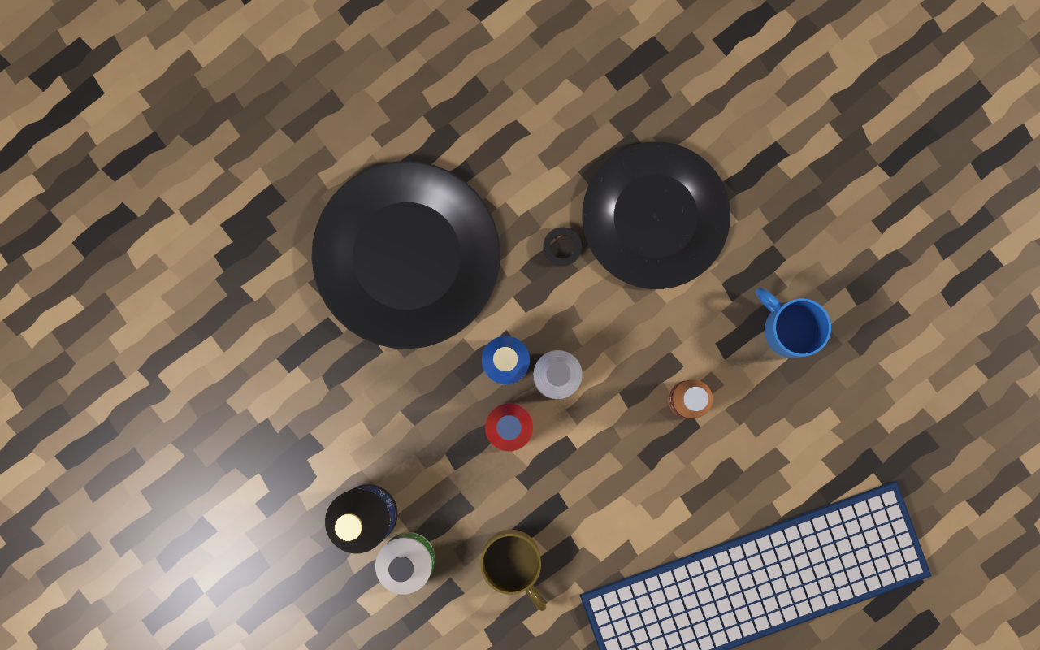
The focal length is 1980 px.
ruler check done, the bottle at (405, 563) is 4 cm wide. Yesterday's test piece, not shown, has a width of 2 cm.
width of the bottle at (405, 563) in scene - 4 cm.
